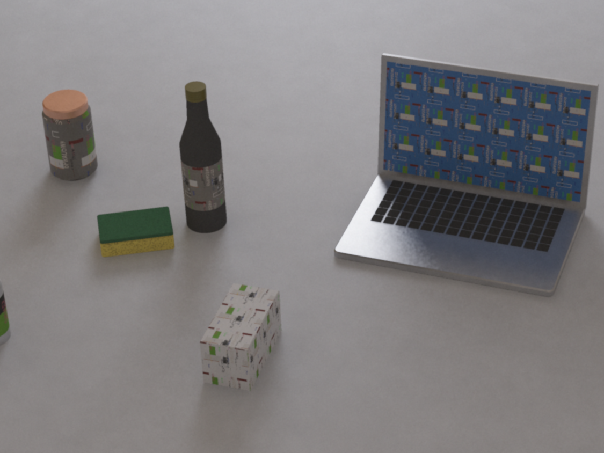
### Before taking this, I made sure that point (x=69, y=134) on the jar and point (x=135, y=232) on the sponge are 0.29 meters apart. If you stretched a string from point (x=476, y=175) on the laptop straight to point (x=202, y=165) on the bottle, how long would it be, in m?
0.55 meters

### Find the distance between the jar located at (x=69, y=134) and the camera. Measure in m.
3.28 meters

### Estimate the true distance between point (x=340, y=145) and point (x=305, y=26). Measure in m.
0.54 meters

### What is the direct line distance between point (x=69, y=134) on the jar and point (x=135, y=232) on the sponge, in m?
0.29 meters

